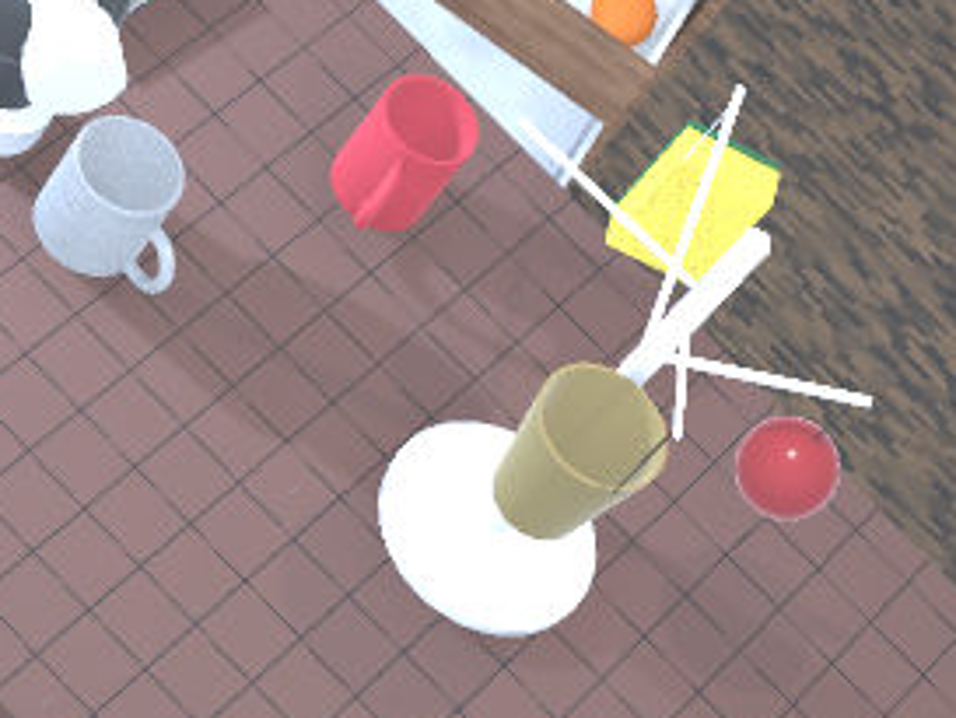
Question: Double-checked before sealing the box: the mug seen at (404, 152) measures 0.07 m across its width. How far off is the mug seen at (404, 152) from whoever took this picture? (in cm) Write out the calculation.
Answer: True span = 7.0 cm (your figure)
Edge pixels: (360, 122), (442, 188)
Apparent span = sqrt((442 - 360)**2 + (188 - 122)**2) = 105 px
Focal length ~ 3950 px
Depth = focal length * true span / apparent span = 3950 * 7.0 / 105 = 263.3 cm
